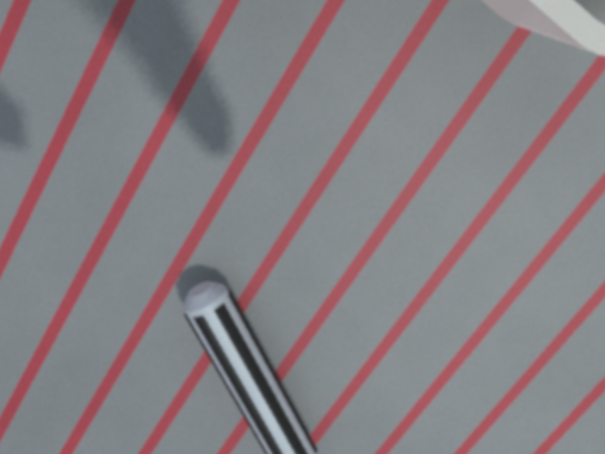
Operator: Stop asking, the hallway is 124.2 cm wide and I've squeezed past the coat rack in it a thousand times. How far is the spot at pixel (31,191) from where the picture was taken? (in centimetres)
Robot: Approximately 20.1 cm.
